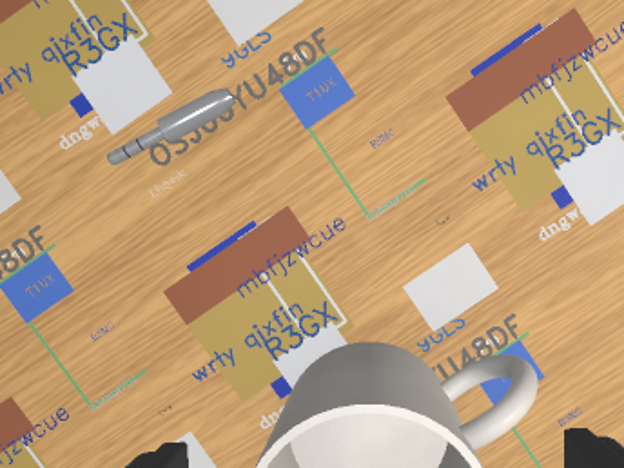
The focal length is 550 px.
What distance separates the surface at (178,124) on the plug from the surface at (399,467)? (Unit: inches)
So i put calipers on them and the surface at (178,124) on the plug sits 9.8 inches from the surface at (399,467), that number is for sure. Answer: 9.8
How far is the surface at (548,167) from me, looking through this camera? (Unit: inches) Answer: 13
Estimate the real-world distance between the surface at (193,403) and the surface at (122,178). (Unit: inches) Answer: 5.8
